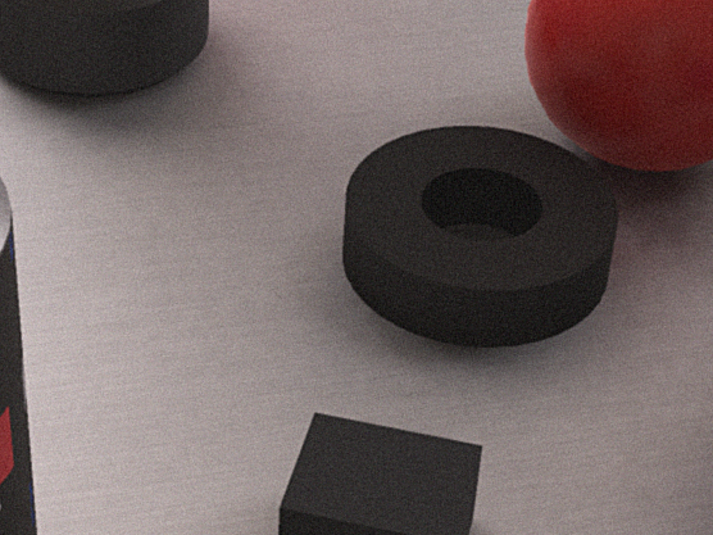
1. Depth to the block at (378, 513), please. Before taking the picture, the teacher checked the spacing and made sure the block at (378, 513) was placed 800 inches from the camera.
About 16.8 inches, going by the photo. Is 800 inches a typo?
